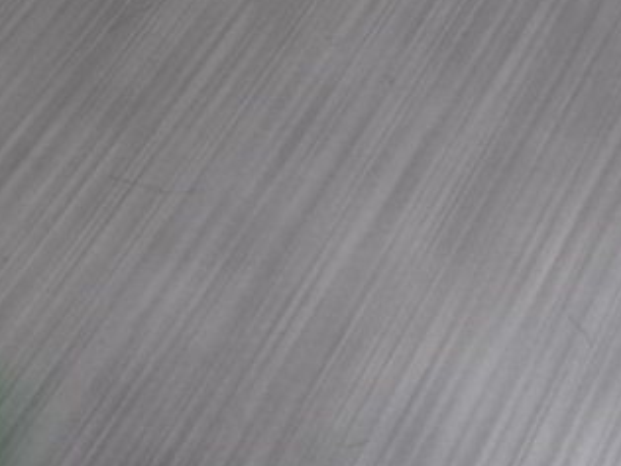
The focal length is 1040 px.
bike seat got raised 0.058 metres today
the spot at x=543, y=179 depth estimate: 0.187 metres
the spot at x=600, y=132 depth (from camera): 0.191 metres
